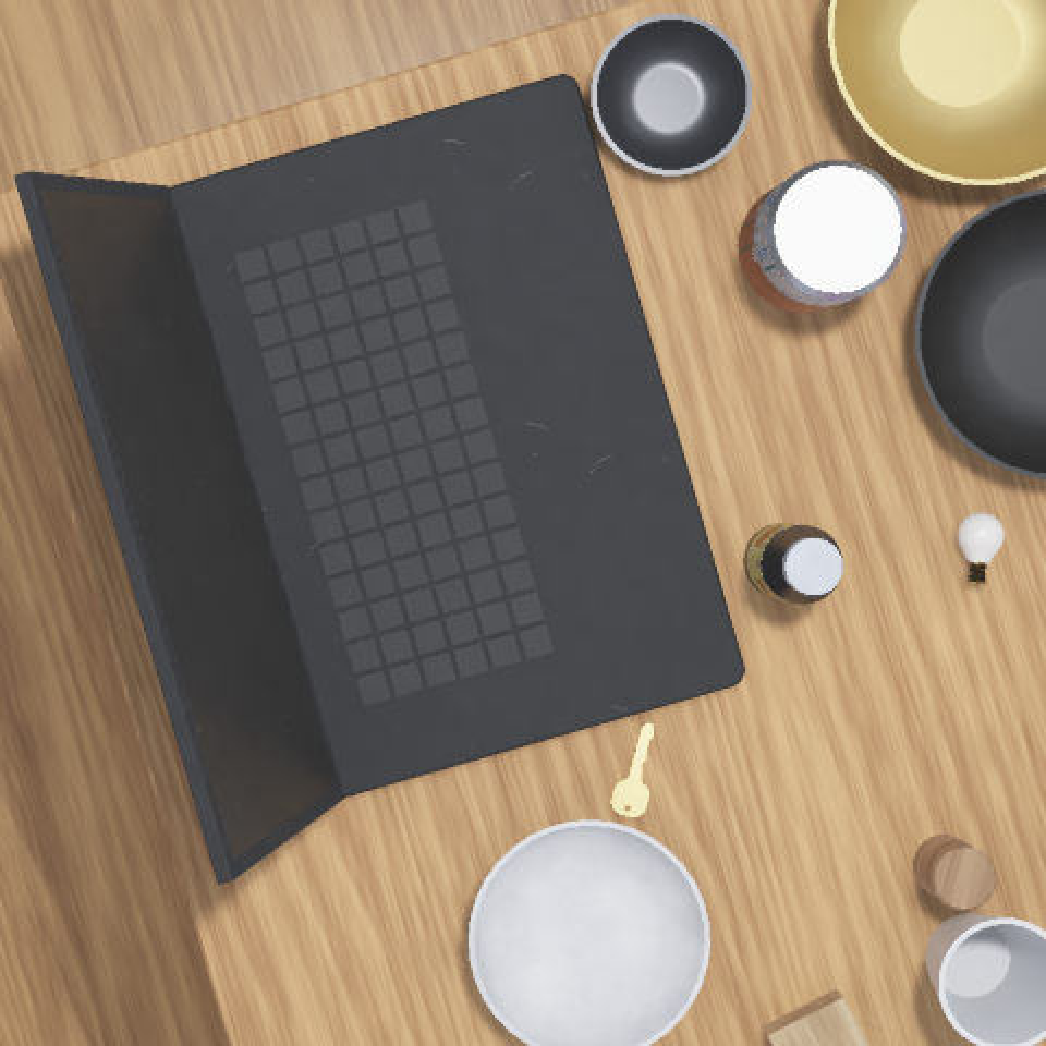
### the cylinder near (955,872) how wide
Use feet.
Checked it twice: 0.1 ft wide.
0.1 ft

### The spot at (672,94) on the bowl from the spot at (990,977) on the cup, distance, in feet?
1.6 ft

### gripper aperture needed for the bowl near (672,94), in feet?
0.3 ft

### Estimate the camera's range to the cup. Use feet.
4.6 ft

